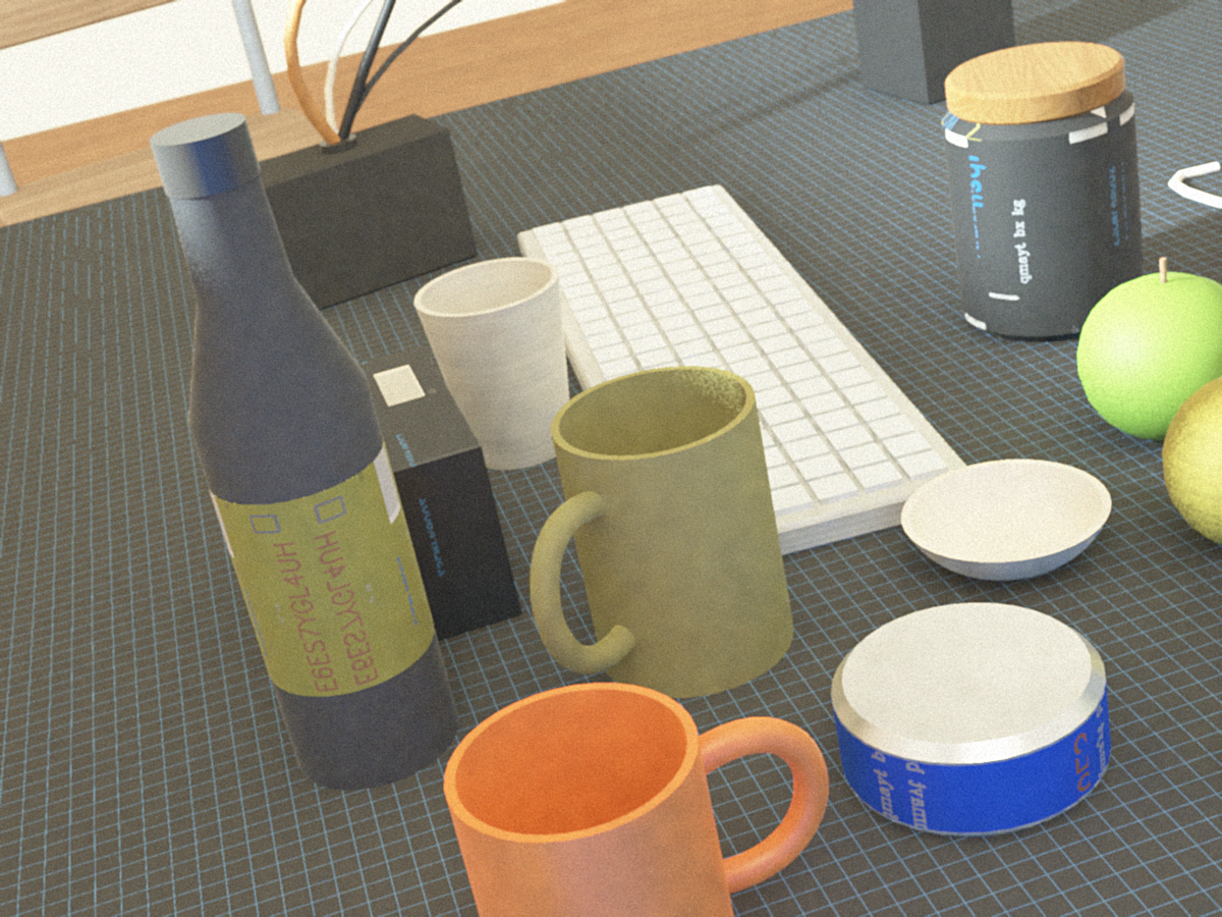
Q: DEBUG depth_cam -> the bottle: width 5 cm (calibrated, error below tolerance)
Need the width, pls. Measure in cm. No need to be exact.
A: 5 cm
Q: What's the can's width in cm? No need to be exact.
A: 7 cm
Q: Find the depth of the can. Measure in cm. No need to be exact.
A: 46 cm
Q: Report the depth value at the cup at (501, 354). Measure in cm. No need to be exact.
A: 68 cm
